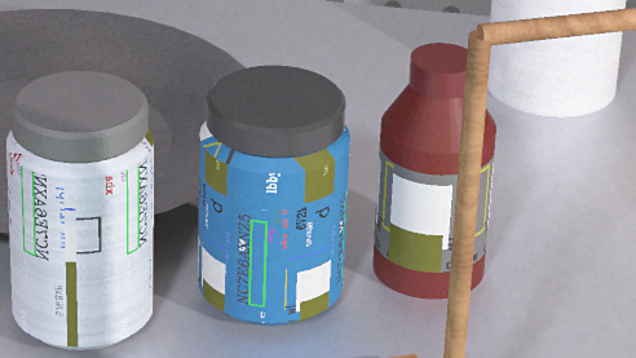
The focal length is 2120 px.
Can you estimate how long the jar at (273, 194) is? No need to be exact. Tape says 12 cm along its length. 12 cm
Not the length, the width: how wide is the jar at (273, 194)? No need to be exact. 7 cm
